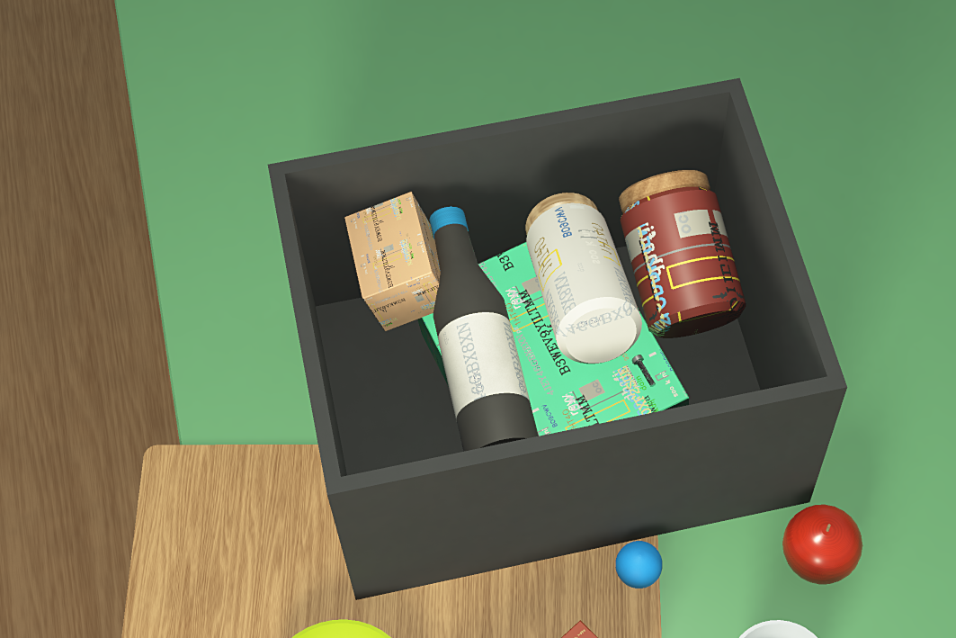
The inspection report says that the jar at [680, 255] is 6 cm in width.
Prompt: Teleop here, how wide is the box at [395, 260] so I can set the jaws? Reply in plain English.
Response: For the box at [395, 260], the width is 5 cm.

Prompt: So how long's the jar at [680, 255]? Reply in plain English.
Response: Along its longest axis, the jar at [680, 255] measures 10 cm.

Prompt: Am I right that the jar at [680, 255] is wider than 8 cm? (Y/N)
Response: N

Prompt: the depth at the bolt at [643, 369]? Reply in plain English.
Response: Relative to the camera, the bolt at [643, 369] sits at a depth of 107 cm.

